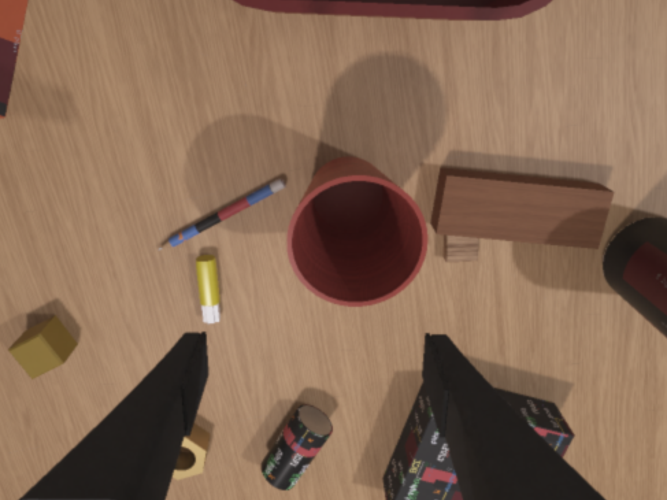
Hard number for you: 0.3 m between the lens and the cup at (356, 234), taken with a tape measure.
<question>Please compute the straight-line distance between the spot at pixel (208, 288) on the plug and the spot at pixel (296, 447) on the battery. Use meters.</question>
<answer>Approx. 0.108 m.</answer>
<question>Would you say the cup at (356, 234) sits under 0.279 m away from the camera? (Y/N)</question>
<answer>N.</answer>
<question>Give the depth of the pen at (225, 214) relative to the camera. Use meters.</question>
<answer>Approx. 0.299 m.</answer>
